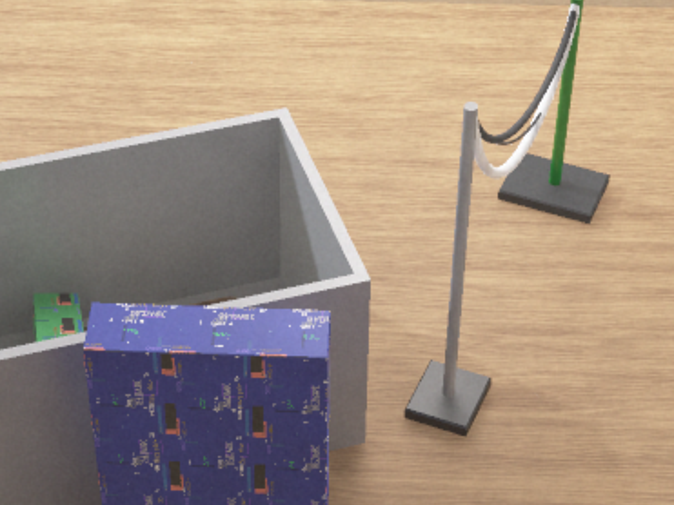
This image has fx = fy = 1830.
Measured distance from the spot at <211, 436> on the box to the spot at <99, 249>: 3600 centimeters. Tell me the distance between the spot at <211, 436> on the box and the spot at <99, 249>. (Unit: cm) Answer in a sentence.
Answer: 3600 centimeters can't be right. It looks like about 37 centimeters.
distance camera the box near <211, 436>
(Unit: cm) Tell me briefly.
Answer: Around 154 centimeters.
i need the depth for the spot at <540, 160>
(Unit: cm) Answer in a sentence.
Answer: The spot at <540, 160> sits about 209 centimeters away.
